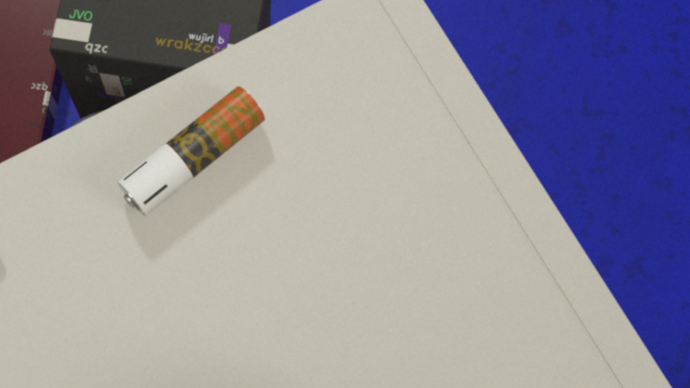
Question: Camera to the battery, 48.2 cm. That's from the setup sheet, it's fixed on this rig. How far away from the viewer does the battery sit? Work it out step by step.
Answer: Distance from the camera = 48.2 cm (as stated)
So the depth is 48.2 cm.
